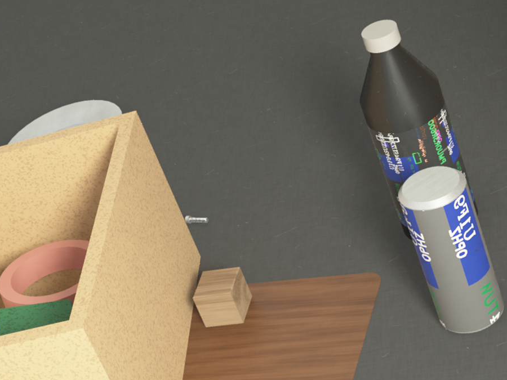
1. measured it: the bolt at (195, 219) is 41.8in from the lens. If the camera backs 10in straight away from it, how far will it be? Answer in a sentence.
It works out to 51.8in.
